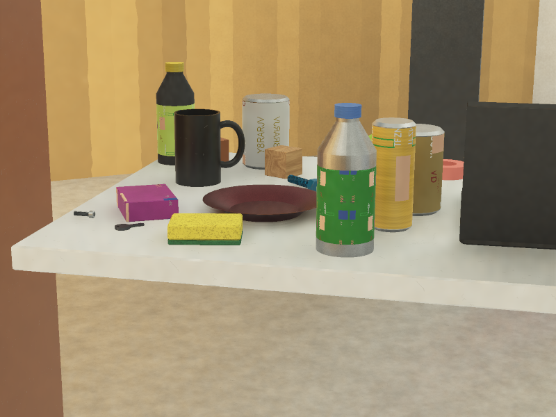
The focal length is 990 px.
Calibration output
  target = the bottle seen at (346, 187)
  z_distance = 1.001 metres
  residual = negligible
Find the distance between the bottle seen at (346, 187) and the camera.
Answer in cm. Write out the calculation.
Depth ≈ 100.1 cm (your figure)
So the depth is 100.1 cm.
